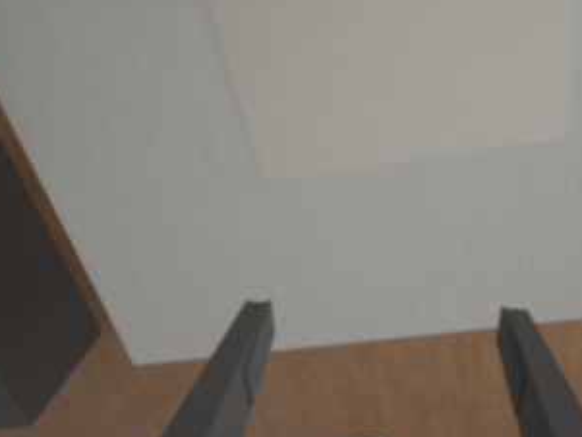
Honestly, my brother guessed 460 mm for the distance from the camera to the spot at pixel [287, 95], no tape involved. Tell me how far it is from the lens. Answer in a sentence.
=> It's 411 mm away.
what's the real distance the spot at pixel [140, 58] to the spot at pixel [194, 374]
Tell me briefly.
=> About 1423 mm, straight-line.
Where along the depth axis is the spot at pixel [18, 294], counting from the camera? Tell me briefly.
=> Approximately 1377 mm.
